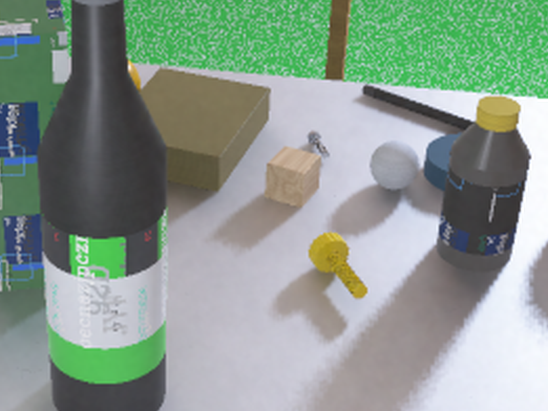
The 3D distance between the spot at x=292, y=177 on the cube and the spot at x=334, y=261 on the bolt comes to 106 mm.
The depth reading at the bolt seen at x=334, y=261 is 952 mm.
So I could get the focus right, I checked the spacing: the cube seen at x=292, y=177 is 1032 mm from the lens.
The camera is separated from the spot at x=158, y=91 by 1130 mm.
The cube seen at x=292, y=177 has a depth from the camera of 1032 mm.
